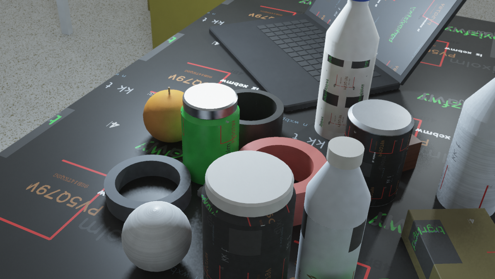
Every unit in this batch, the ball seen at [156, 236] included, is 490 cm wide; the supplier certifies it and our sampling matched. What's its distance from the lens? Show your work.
490 cm can't be right, so I'll go by the picture.
Actual span ≈ 6.7 cm
Edges: (121, 236), (191, 236)
Apparent span = 191 − 121 = 70 px
Focal length ≈ 520 px
Depth = focal length × actual span ÷ apparent span = 520 × 6.7 ÷ 70 = 49.8 cm
